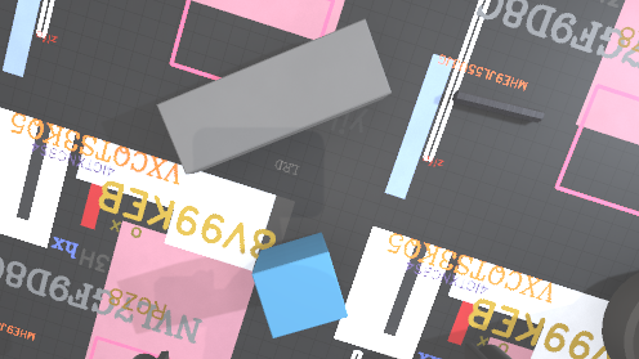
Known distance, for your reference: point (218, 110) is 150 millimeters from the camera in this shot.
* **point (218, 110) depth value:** 150 millimeters
